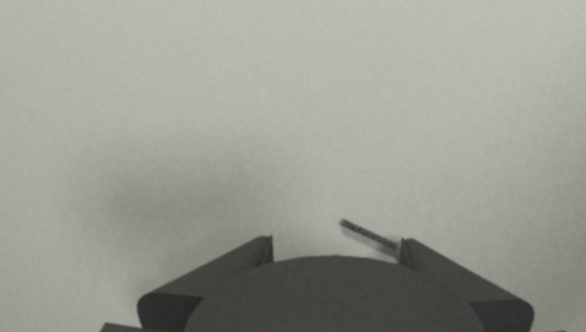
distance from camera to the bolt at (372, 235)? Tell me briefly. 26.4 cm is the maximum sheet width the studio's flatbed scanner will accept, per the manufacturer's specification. The depth is 16.4 cm.
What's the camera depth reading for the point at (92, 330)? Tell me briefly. It's roughly 21.6 cm from the lens.
